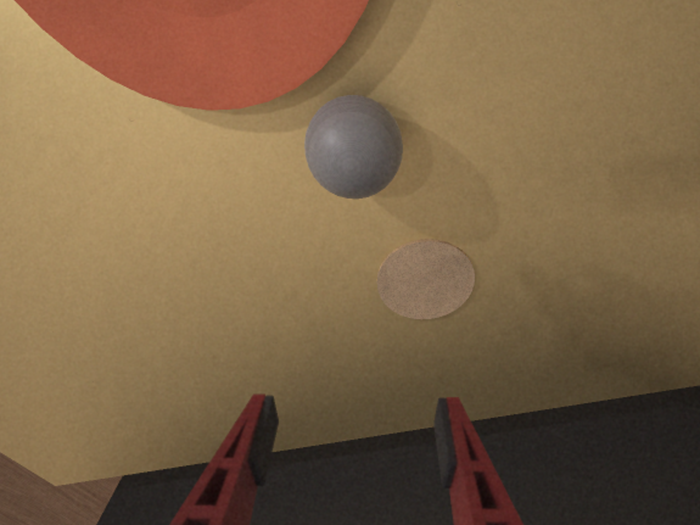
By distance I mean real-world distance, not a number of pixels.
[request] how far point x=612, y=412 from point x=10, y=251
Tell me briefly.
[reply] Roughly 0.765 metres in a straight line.
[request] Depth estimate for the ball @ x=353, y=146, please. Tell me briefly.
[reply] Roughly 0.237 metres from the viewpoint.
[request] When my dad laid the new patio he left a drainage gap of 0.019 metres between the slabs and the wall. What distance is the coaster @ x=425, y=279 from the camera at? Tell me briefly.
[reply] The camera is 0.362 metres from the coaster @ x=425, y=279.
